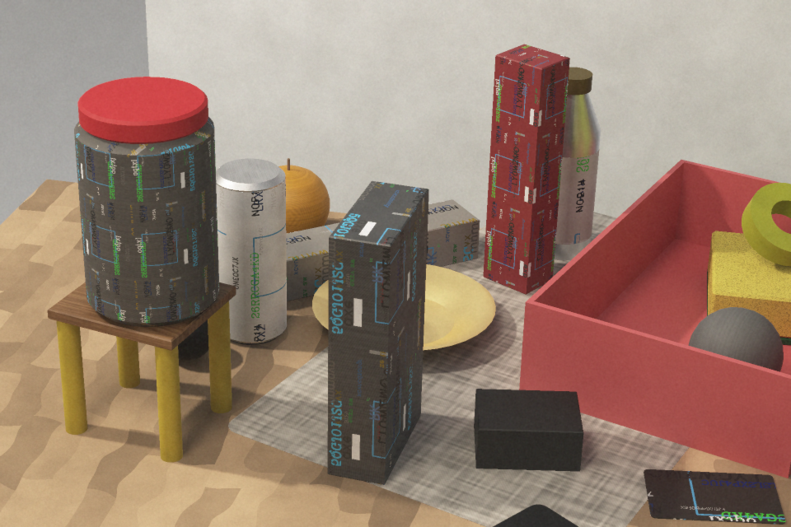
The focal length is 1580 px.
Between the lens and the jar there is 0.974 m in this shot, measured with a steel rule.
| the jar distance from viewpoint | 0.974 m |
